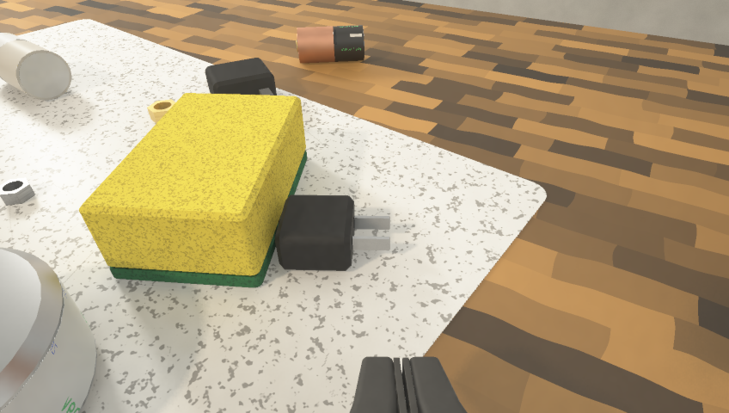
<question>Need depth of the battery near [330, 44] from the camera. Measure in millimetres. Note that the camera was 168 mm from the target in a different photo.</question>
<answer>about 343mm</answer>
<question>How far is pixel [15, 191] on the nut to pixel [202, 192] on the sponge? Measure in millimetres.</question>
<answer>about 121mm</answer>
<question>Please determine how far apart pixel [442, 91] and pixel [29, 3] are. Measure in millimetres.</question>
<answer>about 484mm</answer>
